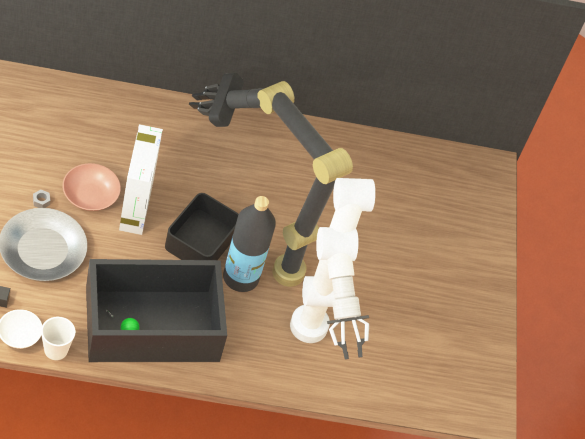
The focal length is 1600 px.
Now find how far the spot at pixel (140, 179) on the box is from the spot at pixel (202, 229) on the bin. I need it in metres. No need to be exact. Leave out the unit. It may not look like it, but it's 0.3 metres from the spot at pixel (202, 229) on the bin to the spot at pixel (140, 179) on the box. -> 0.3
